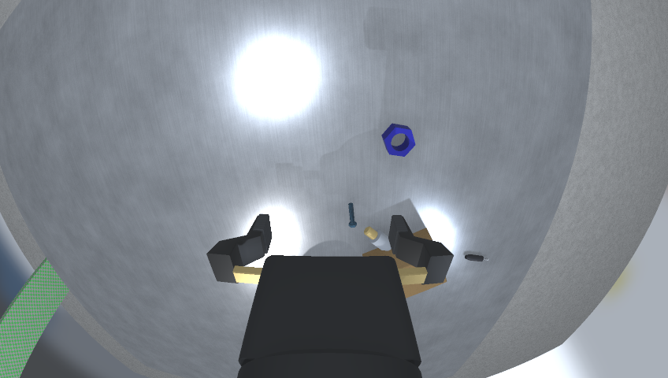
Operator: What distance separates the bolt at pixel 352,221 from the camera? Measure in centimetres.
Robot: 27 cm
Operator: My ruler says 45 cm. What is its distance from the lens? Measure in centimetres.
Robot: 45 cm
